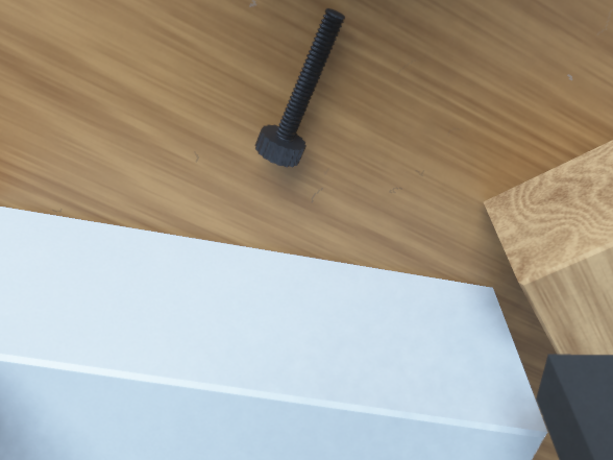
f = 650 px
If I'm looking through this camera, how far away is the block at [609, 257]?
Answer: 114 millimeters
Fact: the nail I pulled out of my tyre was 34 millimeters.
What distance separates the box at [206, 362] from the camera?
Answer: 116 millimeters
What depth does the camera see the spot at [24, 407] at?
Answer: 115 millimeters
